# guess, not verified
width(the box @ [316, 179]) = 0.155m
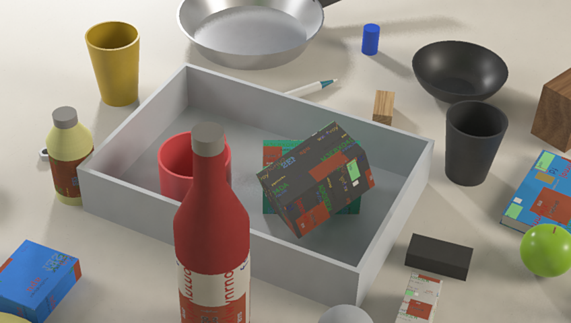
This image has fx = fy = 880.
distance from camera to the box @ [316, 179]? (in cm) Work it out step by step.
Actual span ≈ 12.8 cm
Opposite edges: (273, 209), (360, 147)
Span in the image = √((360 - 273)² + (209 - 147)²) = 107 px
Depth = focal length × actual span / span in the image = 880 × 12.8 / 107 = 105.3 cm
